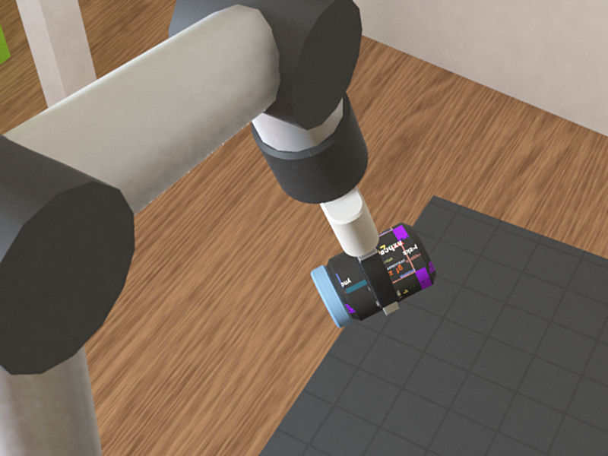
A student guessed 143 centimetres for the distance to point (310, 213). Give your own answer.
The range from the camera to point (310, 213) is 254 centimetres.
